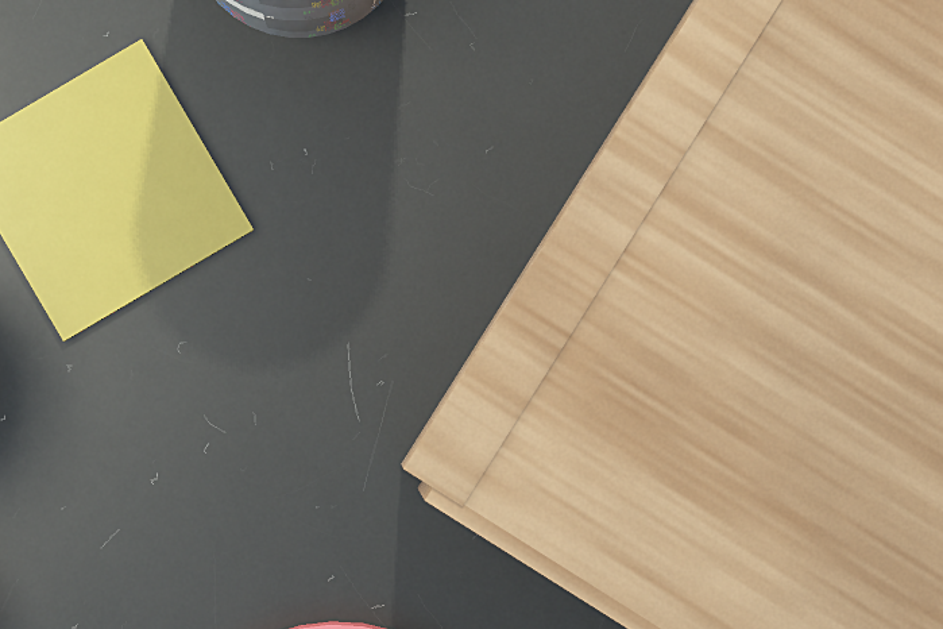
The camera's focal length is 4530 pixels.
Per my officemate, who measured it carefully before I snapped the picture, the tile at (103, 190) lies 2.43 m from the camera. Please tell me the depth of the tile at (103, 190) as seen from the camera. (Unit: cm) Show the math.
Depth = 243.0 cm (as stated)
So the depth is 243.0 cm.
